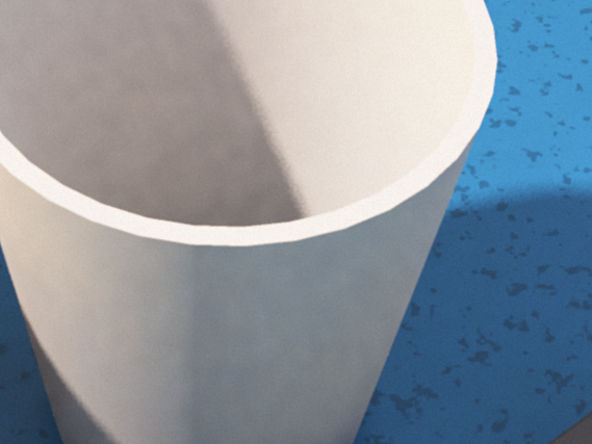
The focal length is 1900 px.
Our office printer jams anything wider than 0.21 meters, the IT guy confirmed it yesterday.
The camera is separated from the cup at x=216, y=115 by 0.32 meters.
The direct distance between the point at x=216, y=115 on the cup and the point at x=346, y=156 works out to 0.02 meters.
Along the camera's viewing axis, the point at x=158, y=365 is 0.27 meters out.
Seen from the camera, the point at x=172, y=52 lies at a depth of 0.31 meters.
